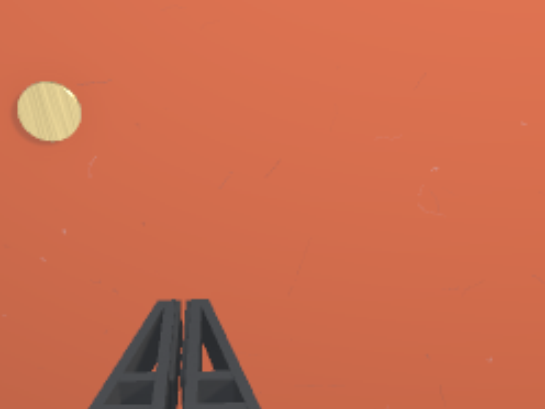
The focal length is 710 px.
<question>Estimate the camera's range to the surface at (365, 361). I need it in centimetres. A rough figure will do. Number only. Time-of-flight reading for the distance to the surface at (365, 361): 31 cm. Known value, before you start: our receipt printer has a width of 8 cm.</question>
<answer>31</answer>
